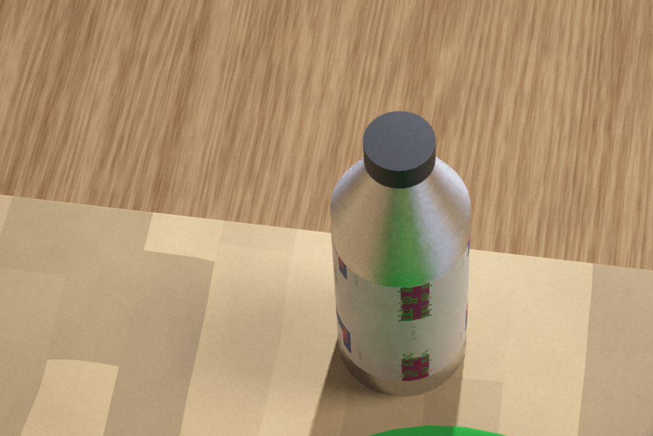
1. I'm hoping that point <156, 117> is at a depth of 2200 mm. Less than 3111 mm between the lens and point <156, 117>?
yes
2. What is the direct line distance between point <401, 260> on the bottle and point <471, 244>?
Close to 1152 mm.
